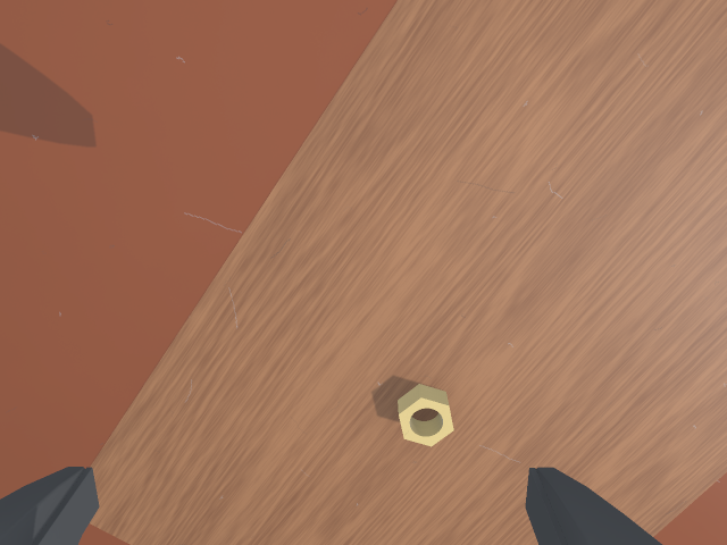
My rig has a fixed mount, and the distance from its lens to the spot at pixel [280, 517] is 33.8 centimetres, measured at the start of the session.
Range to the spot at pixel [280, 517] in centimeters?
33.8 centimetres
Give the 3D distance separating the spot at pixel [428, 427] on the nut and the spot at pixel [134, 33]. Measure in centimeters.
23.2 centimetres
